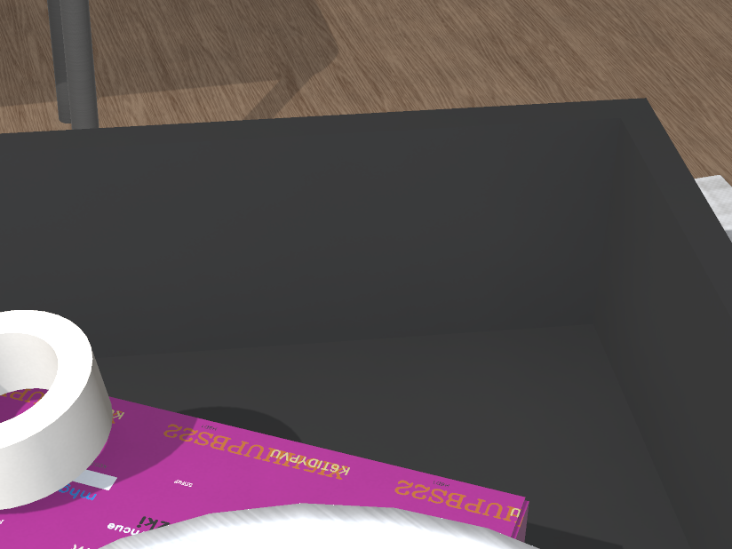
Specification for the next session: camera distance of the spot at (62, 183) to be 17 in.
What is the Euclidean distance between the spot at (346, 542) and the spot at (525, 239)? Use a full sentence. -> The Euclidean distance from the spot at (346, 542) to the spot at (525, 239) measures 8.5 in.
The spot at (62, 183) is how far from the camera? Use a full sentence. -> The range from the camera to the spot at (62, 183) is 17.2 in.
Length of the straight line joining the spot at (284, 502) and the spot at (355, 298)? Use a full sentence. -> A straight line from the spot at (284, 502) to the spot at (355, 298) would be 4.3 in long.
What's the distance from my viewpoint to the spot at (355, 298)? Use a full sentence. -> The distance from the camera to the spot at (355, 298) is 18.6 in.
